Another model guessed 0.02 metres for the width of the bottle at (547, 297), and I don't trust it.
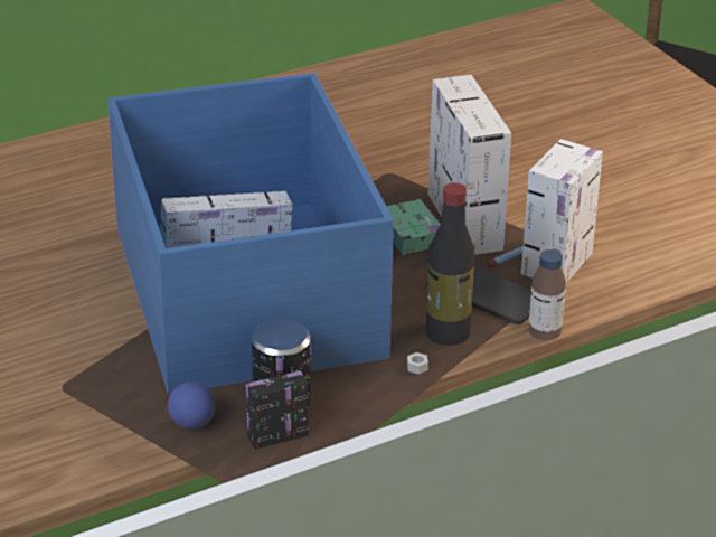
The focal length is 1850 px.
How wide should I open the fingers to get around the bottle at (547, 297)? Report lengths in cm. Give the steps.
Distance from the camera ≈ 247.4 cm
Opposite edges: (532, 293), (564, 296)
Apparent size = √((564 - 532)² + (296 - 293)²) = 32 px
True size = distance from the camera × apparent size / focal length = 247.4 × 32 / 1850 = 4.3 cm
